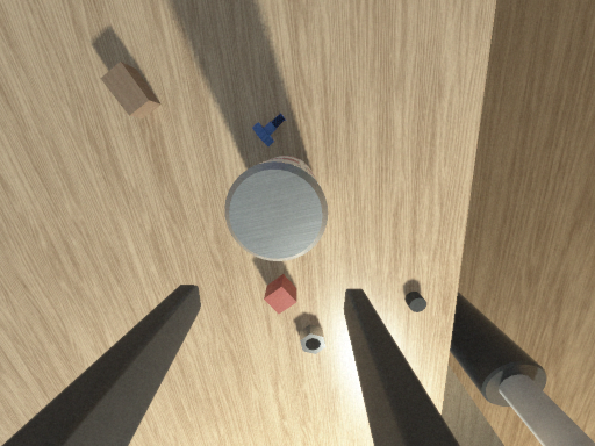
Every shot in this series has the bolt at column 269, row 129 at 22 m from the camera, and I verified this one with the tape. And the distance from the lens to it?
22 m can't be right. It looks like about 22.3 centimeters.
